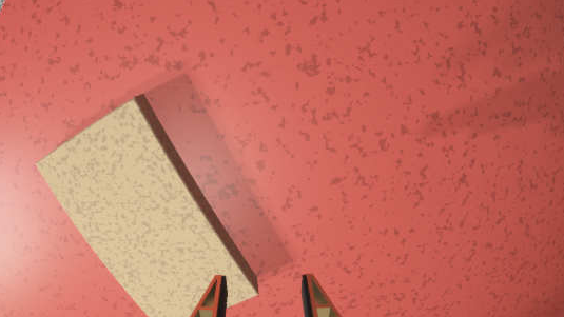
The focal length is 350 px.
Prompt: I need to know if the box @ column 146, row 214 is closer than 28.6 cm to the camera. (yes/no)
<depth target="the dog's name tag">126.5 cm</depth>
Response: Yes.

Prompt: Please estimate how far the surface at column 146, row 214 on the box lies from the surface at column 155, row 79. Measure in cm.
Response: 8.1 cm.

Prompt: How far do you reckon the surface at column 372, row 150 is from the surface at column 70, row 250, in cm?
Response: 23 cm.

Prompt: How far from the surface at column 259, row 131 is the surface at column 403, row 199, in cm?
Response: 11.6 cm.

